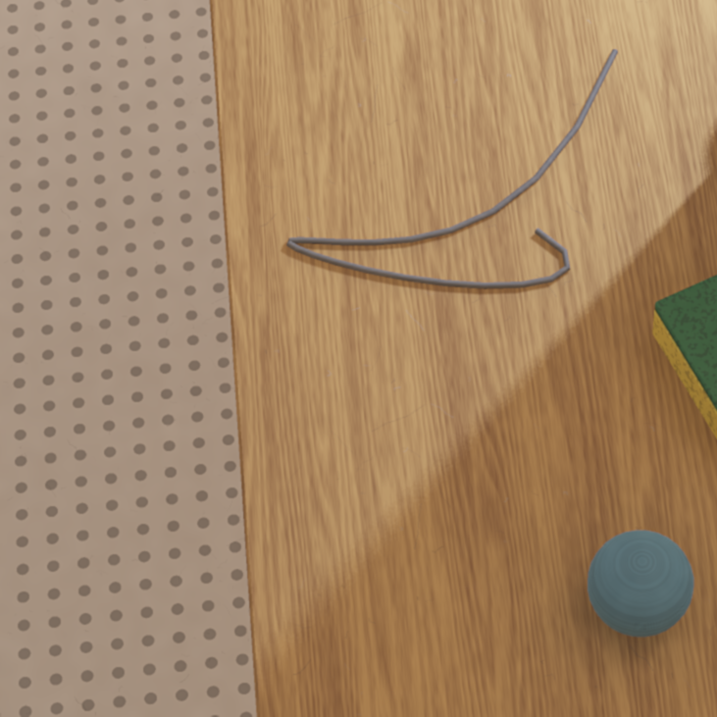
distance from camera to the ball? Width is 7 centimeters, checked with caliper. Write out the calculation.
True size ≈ 7.0 cm, as given
Endpoints: (588, 583), (692, 583)
Size in the image = 692 - 588 = 104 px
Focal length ≈ 2540 px
Distance = focal length * true size / size in the image = 2540 * 7.0 / 104 = 171.0 cm
